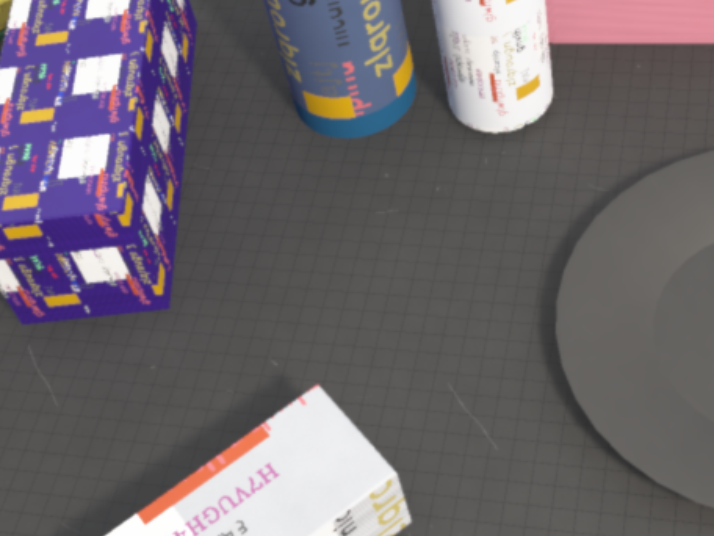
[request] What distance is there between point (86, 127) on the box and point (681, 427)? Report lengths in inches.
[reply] 11.7
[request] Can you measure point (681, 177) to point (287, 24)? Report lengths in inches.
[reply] 7.8
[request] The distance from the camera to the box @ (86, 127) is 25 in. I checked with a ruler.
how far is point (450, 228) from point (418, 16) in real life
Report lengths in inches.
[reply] 5.9
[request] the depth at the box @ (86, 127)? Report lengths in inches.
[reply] 25
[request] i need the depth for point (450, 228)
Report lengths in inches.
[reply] 26
